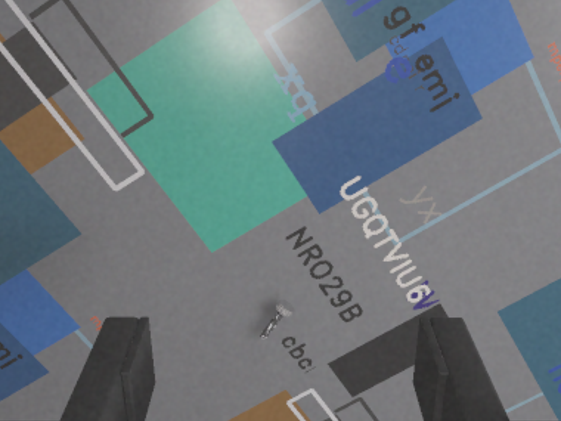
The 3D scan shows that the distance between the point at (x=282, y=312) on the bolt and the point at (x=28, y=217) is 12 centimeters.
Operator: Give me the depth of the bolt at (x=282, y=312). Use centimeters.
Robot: 29.4
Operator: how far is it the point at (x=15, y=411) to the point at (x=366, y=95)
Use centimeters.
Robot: 23.1
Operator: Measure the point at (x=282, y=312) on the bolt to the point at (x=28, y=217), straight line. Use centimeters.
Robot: 12
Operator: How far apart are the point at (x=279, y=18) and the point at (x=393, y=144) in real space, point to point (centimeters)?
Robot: 7.1
